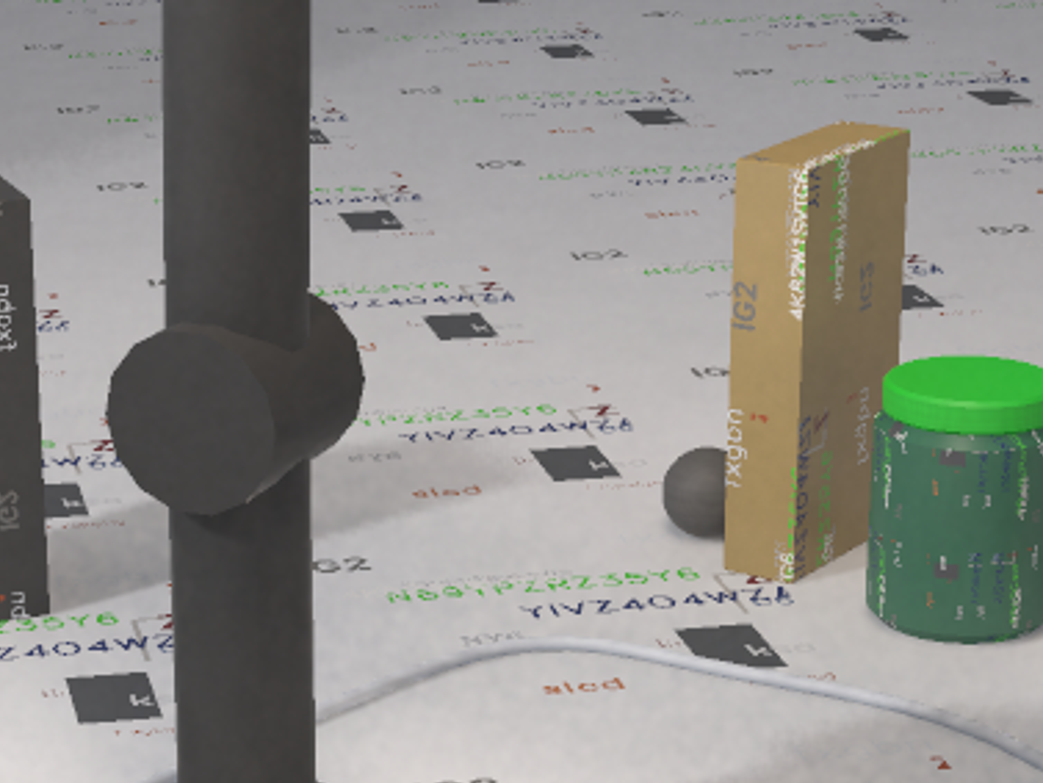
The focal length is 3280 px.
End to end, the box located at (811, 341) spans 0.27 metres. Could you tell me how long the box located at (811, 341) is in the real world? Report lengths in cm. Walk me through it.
Actual size = 27.0 cm (from the question)
So the length is 27.0 cm.
